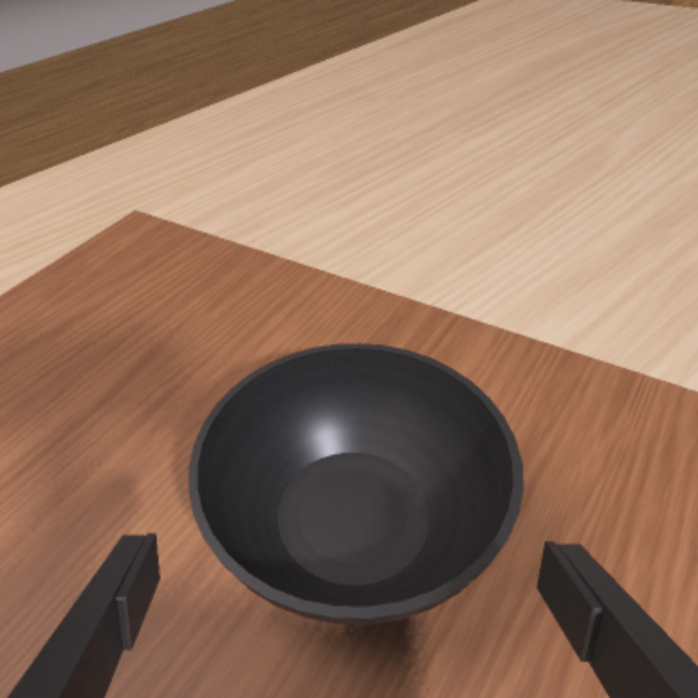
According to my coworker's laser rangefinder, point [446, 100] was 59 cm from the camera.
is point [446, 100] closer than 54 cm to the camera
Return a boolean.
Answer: False
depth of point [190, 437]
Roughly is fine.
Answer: 27 cm from the camera.
